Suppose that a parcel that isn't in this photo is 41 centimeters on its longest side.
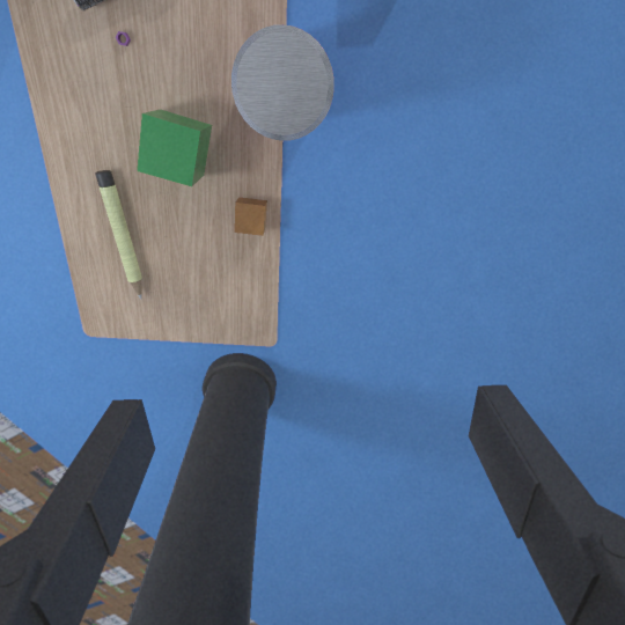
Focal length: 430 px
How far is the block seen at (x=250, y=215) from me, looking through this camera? Its depth is about 41.3 centimeters.
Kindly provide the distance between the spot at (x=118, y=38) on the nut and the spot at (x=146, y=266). Around 21 centimeters, point to point.
